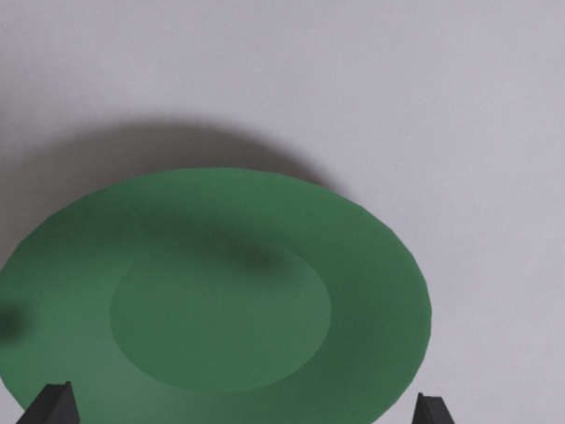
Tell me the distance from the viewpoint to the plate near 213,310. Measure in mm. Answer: 167 millimetres
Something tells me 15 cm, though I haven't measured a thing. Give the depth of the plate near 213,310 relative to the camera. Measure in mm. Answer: 167 millimetres
